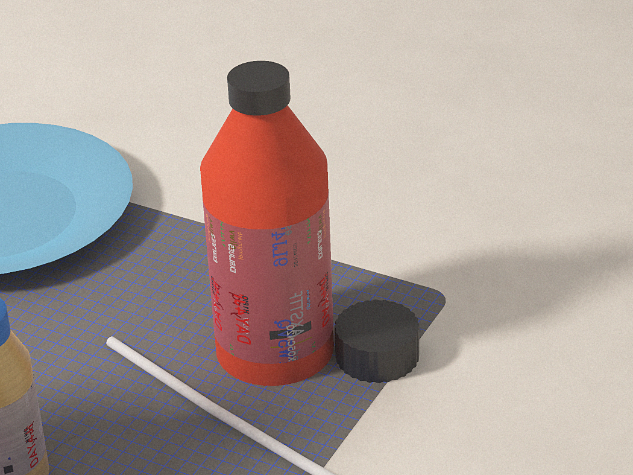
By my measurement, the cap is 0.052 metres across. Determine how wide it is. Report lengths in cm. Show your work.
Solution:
True size = 5.2 cm (given)
No estimate is needed, so the answer is 5.2 cm.
